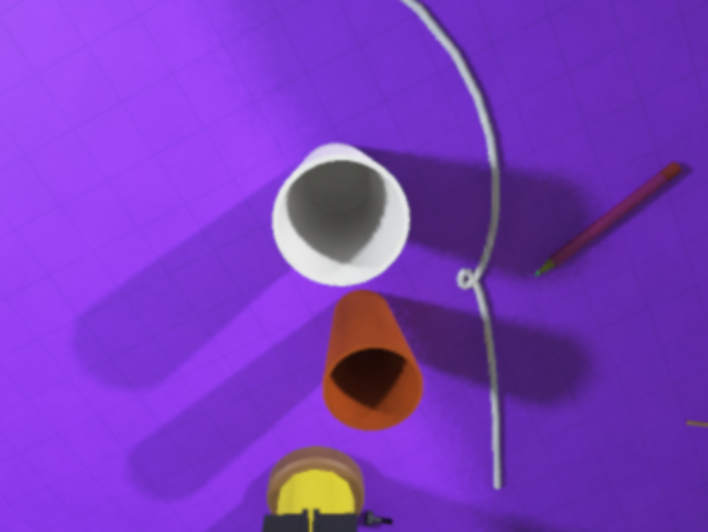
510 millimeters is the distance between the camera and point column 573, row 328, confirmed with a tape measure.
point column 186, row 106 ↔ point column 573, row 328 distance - 360 millimeters
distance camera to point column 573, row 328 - 510 millimeters
